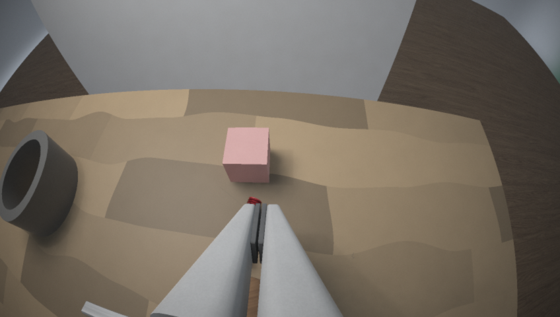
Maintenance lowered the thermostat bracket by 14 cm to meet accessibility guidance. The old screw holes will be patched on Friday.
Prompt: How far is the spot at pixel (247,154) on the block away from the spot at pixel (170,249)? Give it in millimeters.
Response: about 90 millimeters

